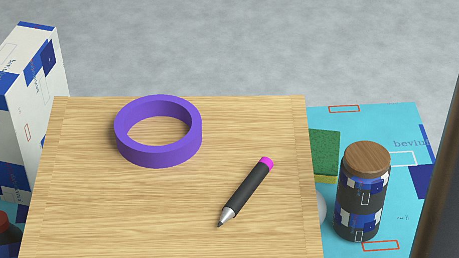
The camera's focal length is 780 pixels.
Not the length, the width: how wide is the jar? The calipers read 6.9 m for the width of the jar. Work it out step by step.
6.9 m can't be right, so I'll go by the picture.
Depth ~ 111.5 cm
Edges: (337, 186), (385, 196)
Size in the image = sqrt((385 - 337)**2 + (196 - 186)**2) = 49 px
Actual size = depth * size in the image / focal length = 111.5 * 49 / 780 = 7.0 cm
